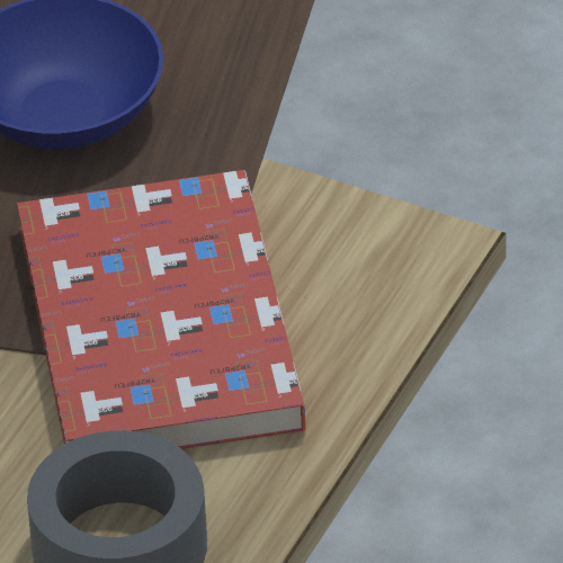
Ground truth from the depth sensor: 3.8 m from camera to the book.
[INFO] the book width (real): 0.16 m
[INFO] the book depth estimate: 3.8 m
